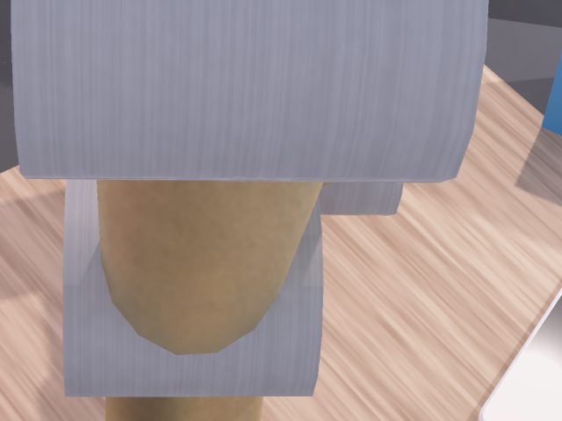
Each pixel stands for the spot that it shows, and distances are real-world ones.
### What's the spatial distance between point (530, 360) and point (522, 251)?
72 mm.

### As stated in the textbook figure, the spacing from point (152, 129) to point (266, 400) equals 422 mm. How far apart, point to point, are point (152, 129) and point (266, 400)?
422 mm.

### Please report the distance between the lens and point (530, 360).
673 mm.

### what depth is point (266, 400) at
659 mm.

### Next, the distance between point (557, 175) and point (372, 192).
214 mm.

